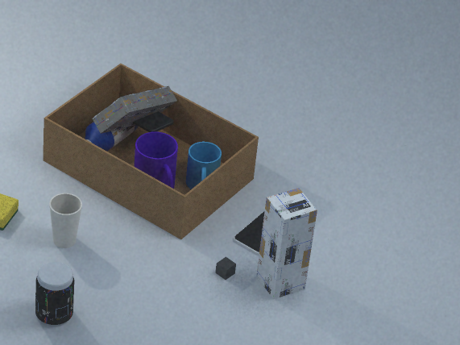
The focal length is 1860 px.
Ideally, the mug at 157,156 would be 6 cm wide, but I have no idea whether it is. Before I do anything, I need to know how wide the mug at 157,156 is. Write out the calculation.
Depth ≈ 394.3 cm
Endpoints: (135, 157), (176, 161)
Apparent size = √((176 - 135)² + (161 - 157)²) = 41 px
True size = depth · apparent size / focal length = 394.3 · 41 / 1860 = 8.7 cm
